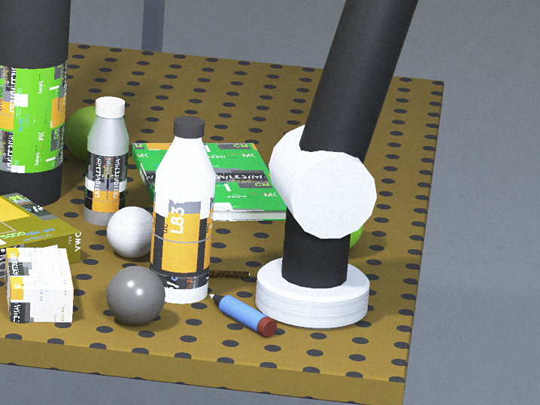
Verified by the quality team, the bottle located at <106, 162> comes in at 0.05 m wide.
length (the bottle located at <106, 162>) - 0.16 m
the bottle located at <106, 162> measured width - 0.05 m
